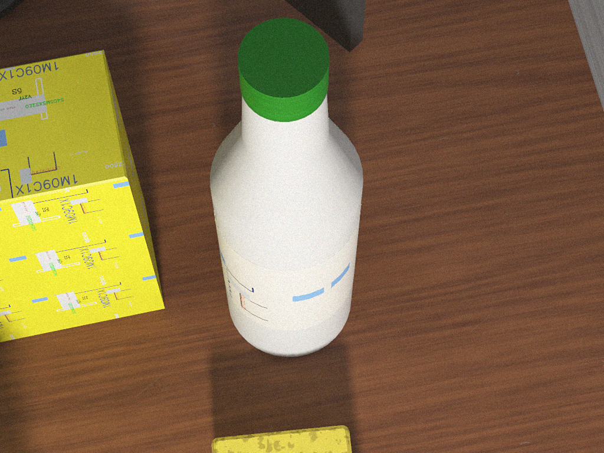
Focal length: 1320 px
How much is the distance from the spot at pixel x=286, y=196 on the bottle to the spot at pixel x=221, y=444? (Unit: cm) 15.5
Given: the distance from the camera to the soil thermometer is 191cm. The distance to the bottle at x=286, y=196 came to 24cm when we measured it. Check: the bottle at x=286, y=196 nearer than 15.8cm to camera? no
